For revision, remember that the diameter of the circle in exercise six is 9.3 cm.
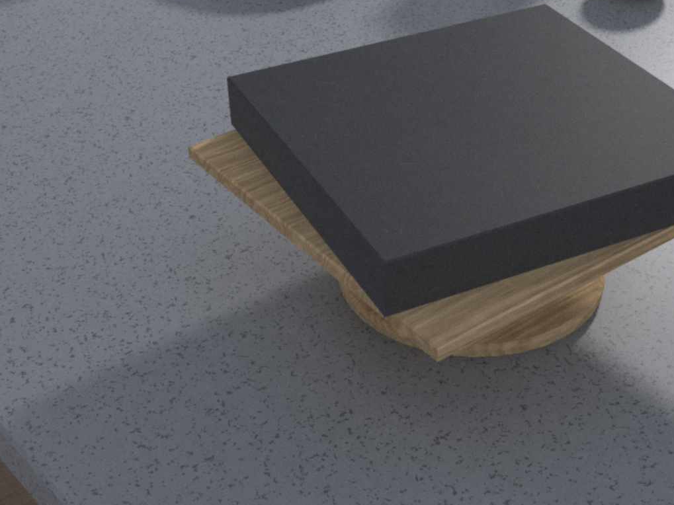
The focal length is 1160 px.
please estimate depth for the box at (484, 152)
51.6 cm, roughly.
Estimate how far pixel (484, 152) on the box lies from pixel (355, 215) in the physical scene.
approx 7.5 cm
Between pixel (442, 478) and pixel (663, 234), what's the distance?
Approximately 14.5 cm.
